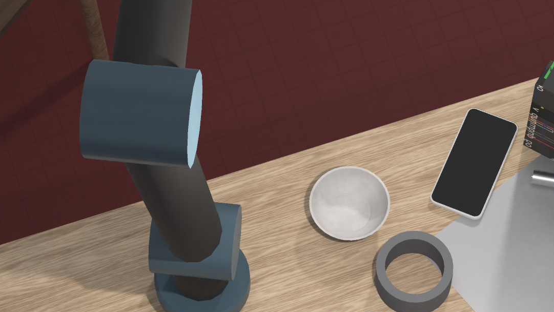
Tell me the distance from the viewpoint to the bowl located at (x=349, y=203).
about 2.62 m

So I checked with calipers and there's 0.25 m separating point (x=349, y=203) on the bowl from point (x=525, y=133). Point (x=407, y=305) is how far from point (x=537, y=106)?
about 0.3 m

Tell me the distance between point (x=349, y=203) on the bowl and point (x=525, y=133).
0.25 m

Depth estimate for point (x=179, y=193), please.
about 2.06 m

